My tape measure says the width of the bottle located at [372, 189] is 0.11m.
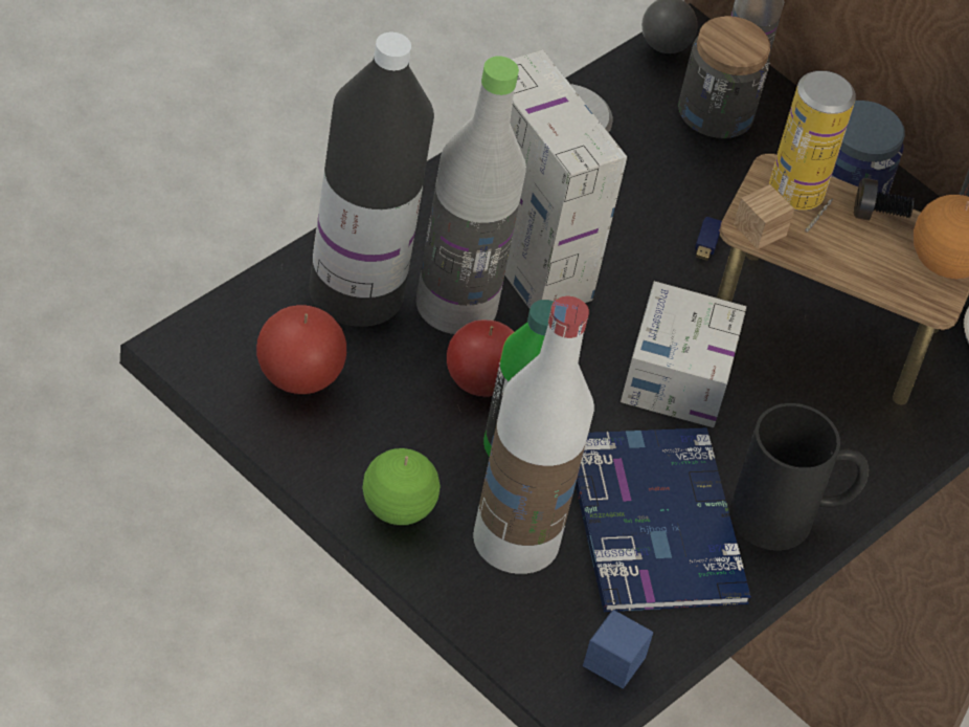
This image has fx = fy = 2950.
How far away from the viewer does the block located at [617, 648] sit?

3.18m

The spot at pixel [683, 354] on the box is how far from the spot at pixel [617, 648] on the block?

0.41m

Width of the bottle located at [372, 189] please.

0.11m

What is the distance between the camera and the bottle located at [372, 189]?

3.29m

